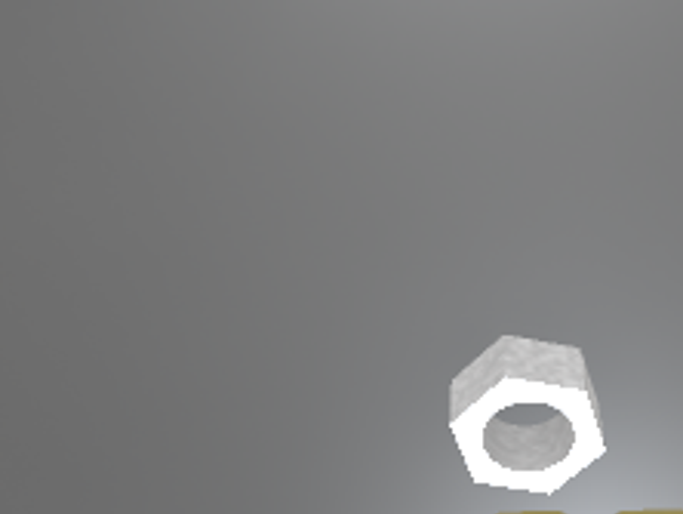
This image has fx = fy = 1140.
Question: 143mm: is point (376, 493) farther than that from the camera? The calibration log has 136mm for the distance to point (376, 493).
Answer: Nope.

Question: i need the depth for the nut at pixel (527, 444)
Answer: 126mm.

